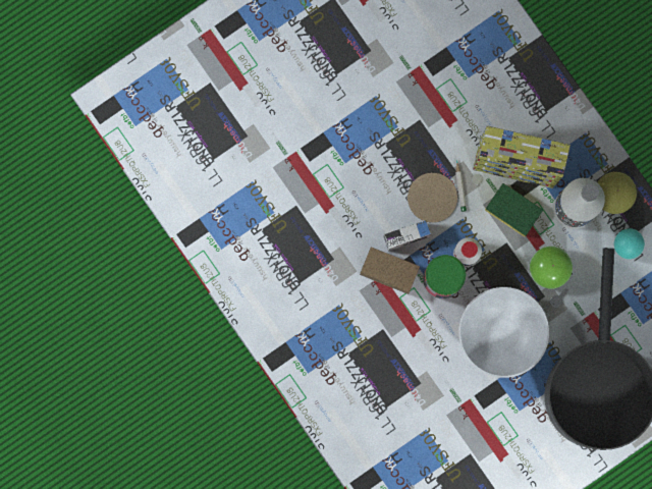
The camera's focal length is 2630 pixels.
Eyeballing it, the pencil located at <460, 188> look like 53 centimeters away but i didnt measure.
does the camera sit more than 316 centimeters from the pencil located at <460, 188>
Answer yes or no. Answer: Yes.
